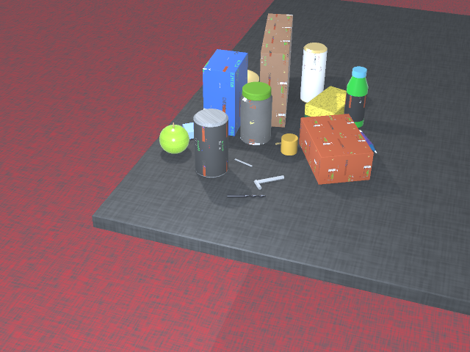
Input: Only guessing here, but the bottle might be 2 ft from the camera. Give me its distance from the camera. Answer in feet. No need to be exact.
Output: 5 ft
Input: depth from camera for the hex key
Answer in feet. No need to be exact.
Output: 4 ft
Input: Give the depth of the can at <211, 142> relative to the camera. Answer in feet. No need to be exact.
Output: 4 ft
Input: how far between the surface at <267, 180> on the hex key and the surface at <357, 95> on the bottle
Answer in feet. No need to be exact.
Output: 1 ft
